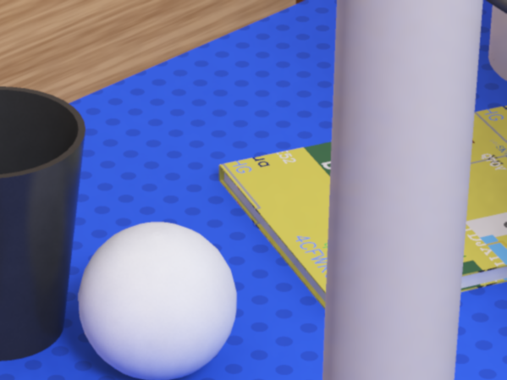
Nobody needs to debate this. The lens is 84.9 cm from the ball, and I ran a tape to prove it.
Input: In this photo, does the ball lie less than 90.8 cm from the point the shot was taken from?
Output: Yep.
